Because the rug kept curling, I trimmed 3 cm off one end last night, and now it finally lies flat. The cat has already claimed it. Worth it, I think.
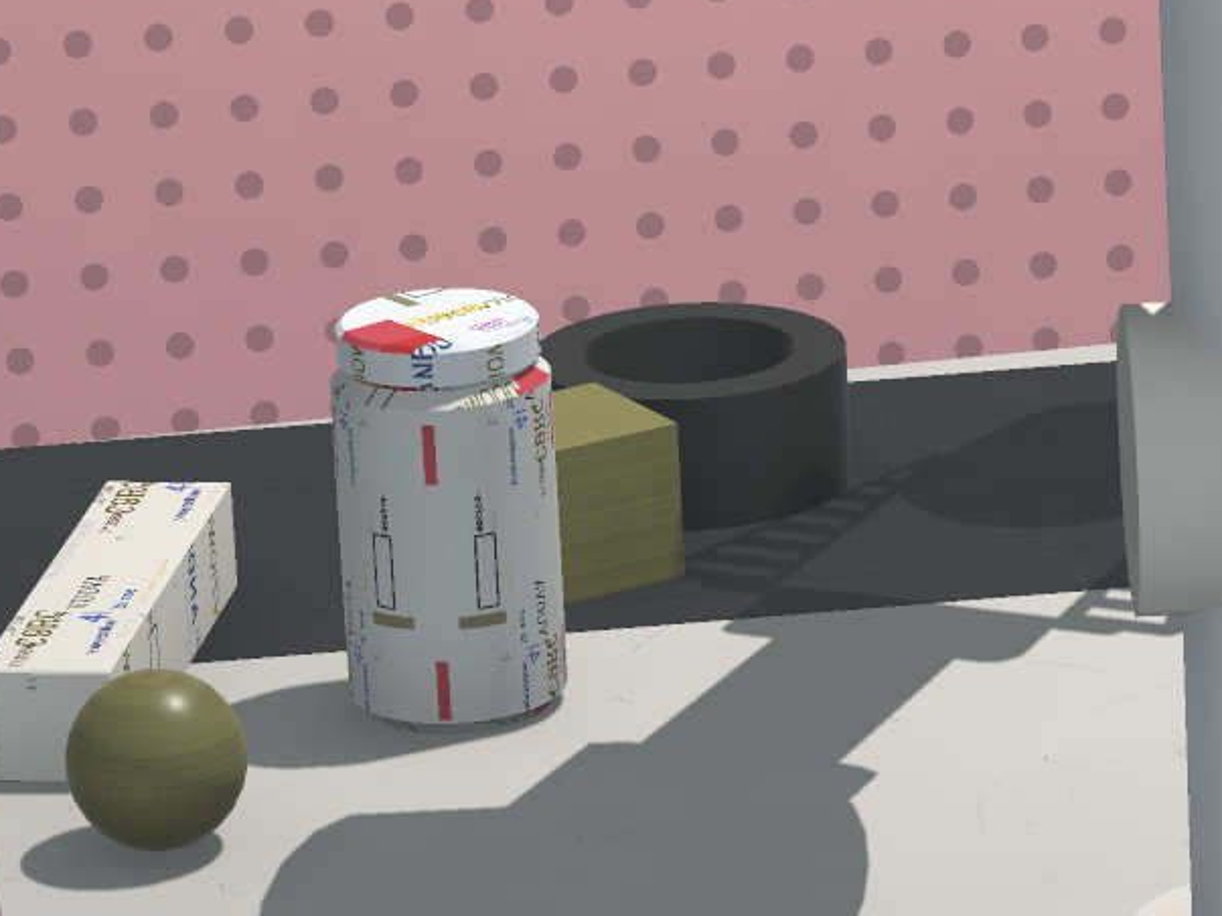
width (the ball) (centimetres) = 6
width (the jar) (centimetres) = 7
